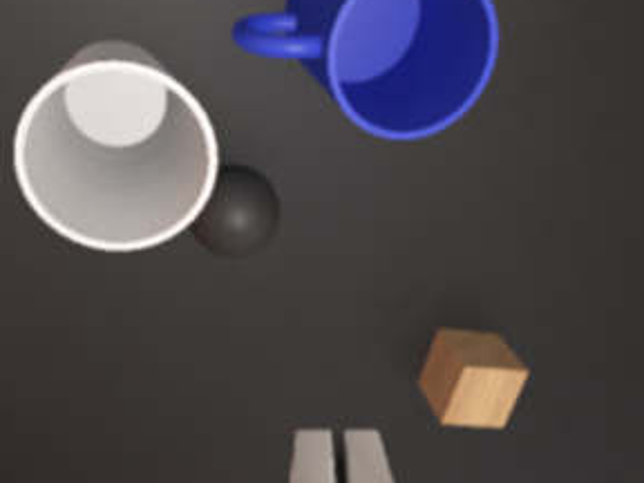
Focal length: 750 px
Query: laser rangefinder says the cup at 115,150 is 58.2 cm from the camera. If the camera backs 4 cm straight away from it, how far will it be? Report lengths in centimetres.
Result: 62.2 cm.
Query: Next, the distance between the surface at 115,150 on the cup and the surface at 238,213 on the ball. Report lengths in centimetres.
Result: ~11 cm.
